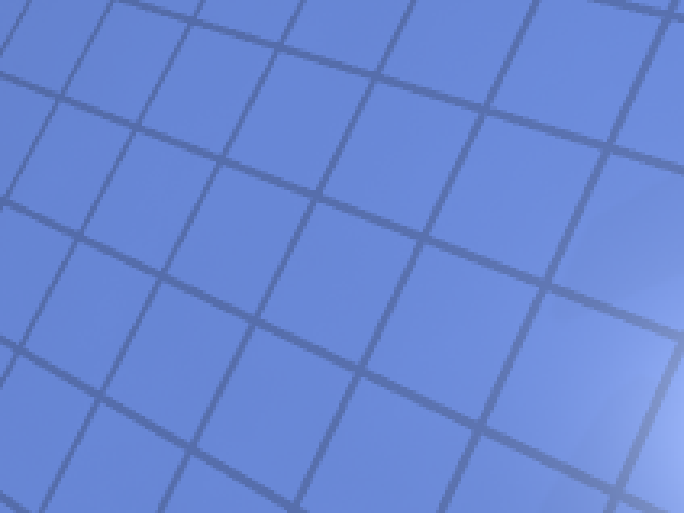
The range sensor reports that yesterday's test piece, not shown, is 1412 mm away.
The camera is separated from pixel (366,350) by 198 mm.
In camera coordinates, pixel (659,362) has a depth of 168 mm.
